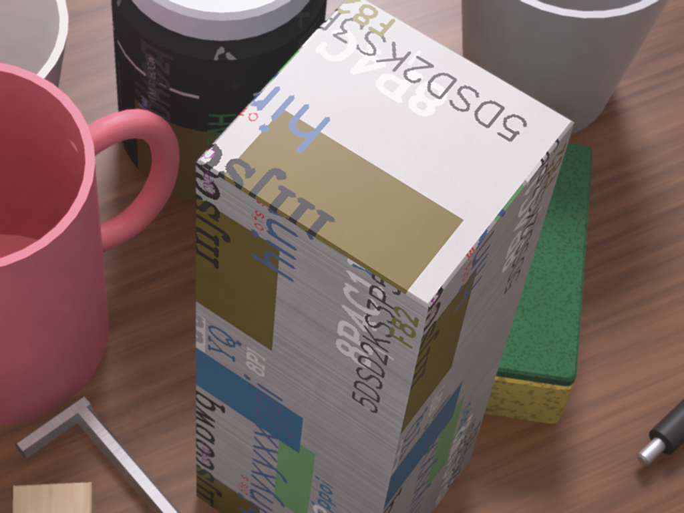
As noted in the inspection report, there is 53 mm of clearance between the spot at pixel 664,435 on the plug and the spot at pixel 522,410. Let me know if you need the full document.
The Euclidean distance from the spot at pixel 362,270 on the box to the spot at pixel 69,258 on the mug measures 167 mm.
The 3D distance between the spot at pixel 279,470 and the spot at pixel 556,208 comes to 164 mm.
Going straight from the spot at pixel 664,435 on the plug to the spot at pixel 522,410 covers 53 mm.
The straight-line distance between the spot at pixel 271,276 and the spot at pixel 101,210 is 237 mm.
